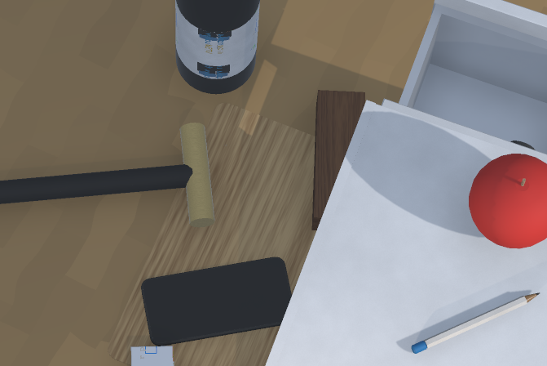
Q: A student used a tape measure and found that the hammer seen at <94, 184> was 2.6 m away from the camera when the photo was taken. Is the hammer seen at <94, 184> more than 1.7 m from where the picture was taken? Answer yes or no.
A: yes
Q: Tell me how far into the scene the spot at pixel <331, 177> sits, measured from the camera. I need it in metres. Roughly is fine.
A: 2.6
